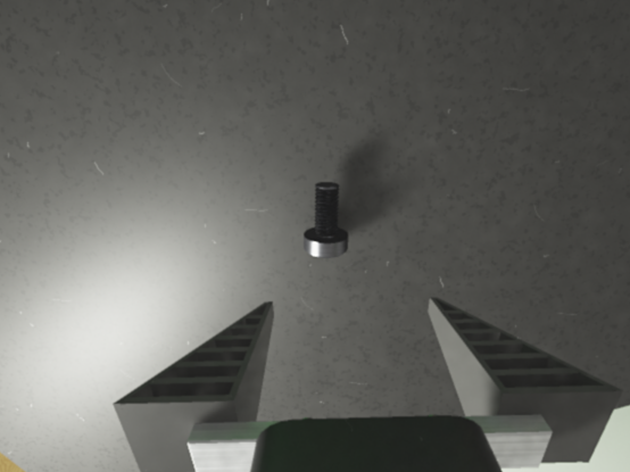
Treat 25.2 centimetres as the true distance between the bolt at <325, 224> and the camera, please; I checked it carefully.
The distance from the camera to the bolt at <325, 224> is 25.2 centimetres.
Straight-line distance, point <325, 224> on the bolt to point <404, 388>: 22.8 centimetres.
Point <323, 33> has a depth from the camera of 22.1 centimetres.
